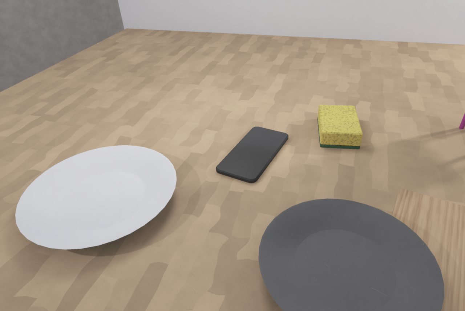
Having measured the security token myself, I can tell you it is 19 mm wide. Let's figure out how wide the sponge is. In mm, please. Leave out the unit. 73
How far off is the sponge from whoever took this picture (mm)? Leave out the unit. 601
